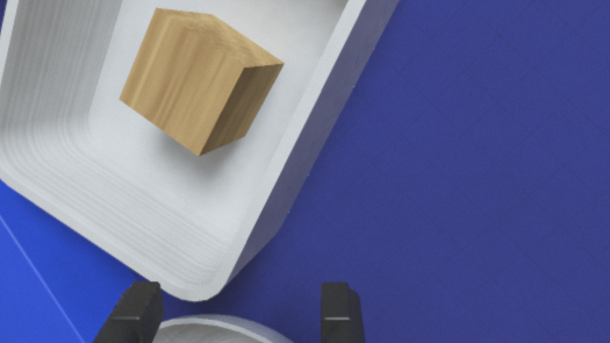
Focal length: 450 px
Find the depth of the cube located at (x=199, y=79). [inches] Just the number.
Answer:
7.6
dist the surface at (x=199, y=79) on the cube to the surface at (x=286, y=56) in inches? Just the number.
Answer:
2
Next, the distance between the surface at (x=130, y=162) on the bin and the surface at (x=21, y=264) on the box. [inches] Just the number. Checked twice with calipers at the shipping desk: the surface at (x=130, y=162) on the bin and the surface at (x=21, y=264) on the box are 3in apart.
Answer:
3
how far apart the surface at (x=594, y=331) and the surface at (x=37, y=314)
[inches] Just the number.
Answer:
11.4
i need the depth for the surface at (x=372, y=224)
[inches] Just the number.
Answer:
9.3
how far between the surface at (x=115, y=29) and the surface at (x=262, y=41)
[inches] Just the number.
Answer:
3.4
